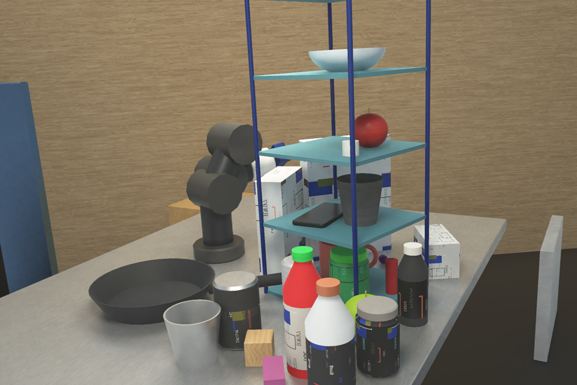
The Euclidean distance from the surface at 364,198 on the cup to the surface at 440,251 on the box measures 23 centimeters.
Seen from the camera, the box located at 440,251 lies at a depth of 111 centimeters.
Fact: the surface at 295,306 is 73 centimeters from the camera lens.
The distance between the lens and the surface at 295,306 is 73 centimeters.
